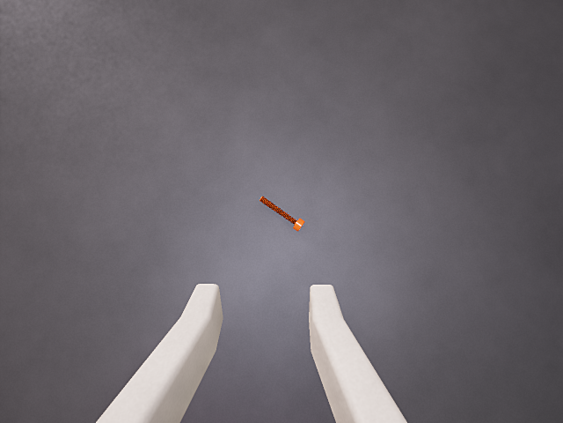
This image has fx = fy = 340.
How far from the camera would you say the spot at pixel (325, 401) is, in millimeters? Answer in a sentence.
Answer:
The range from the camera to the spot at pixel (325, 401) is 195 mm.
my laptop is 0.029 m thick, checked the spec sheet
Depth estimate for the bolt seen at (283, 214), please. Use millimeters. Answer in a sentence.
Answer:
The z-distance from the camera to the bolt seen at (283, 214) is 207 mm.
